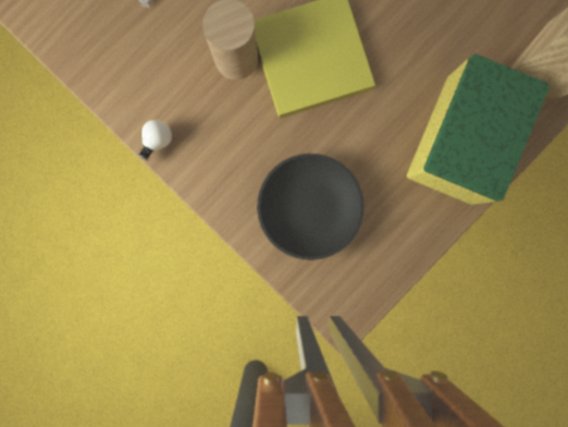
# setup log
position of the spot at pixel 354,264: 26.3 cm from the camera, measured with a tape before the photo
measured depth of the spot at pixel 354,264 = 26.3 cm
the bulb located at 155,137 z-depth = 24.3 cm
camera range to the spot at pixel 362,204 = 24.6 cm
